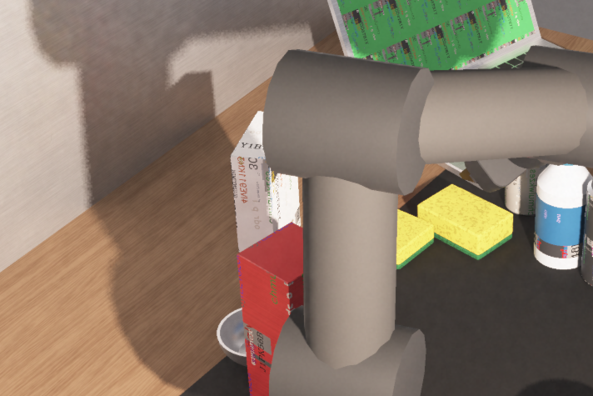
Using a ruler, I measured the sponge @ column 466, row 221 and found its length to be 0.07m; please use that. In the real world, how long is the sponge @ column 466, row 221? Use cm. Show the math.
Physical span = 7.0 cm (from the question)
So the length is 7.0 cm.
